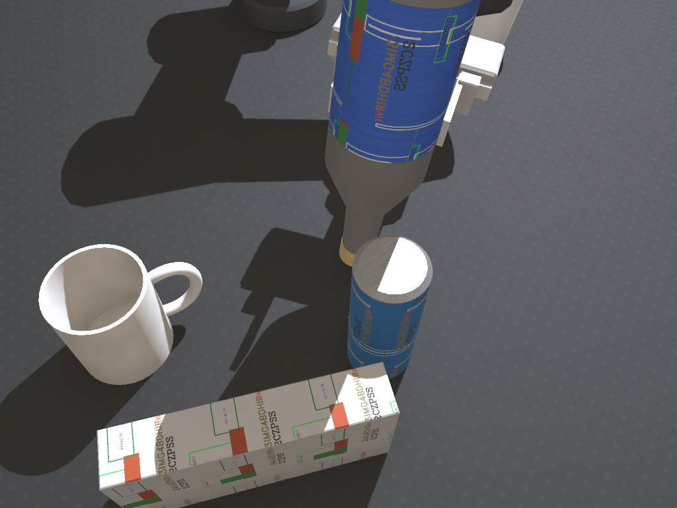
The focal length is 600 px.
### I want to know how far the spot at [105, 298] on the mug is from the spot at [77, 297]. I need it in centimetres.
3 cm

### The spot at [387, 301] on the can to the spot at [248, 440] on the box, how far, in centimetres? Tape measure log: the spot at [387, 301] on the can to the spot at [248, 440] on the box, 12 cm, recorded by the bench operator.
12 cm

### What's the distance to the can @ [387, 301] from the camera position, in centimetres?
37.8 cm

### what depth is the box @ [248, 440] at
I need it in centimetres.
36.9 cm

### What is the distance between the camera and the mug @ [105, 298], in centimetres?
49.8 cm

